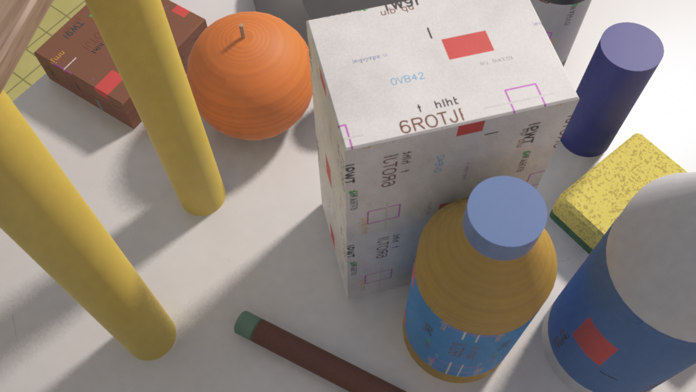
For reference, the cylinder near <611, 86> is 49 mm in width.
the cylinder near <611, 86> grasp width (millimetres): 49
